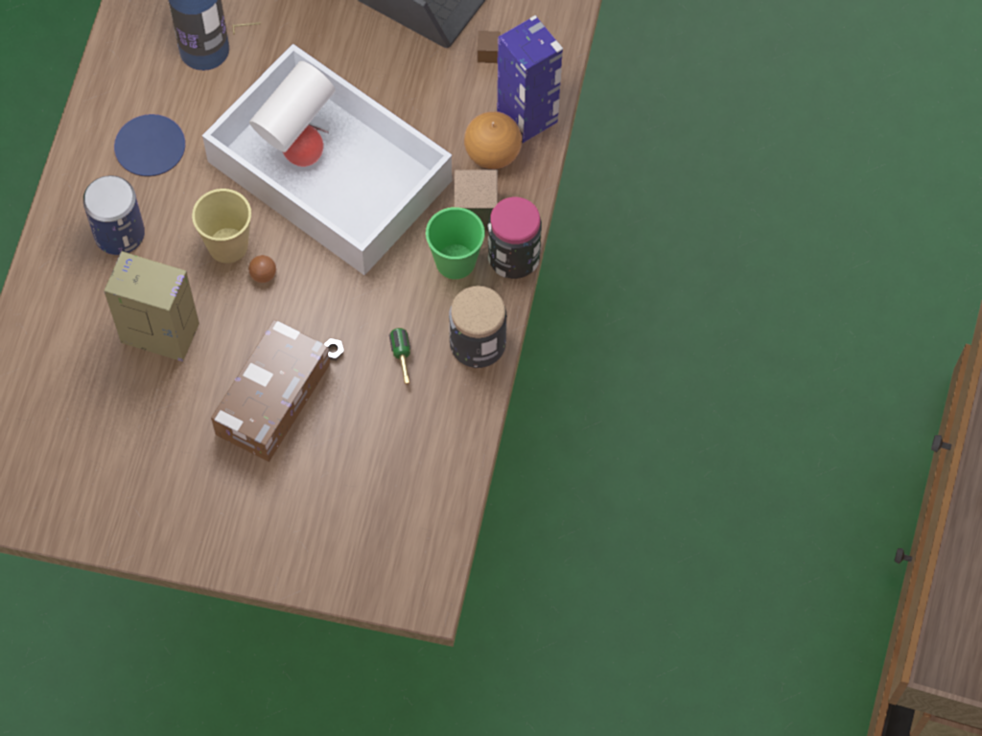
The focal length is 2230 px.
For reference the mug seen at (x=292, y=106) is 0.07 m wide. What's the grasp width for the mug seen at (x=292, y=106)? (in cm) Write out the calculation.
True size = 7.0 cm (your figure)
So the width is 7.0 cm.
